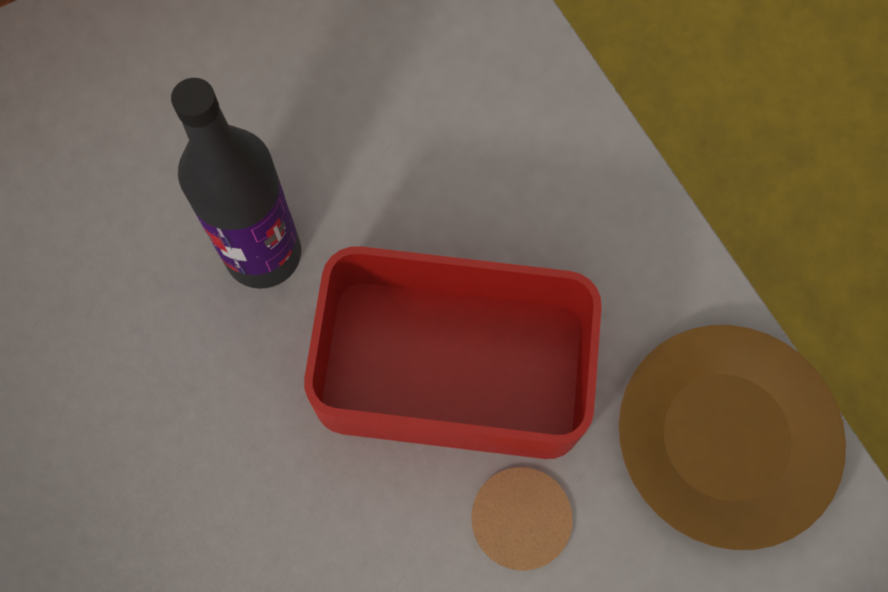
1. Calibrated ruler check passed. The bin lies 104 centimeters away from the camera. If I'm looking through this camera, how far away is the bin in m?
1.04 meters
